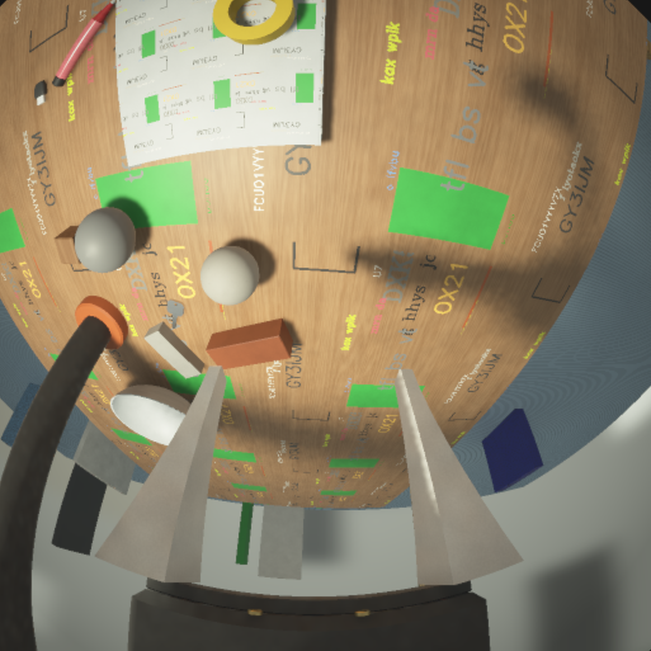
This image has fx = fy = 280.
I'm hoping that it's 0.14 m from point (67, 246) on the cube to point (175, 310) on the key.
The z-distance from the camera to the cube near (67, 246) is 0.211 m.
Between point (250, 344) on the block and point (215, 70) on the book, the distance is 0.274 m.
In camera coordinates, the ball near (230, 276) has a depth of 0.23 m.
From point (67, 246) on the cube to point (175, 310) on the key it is 0.158 m.
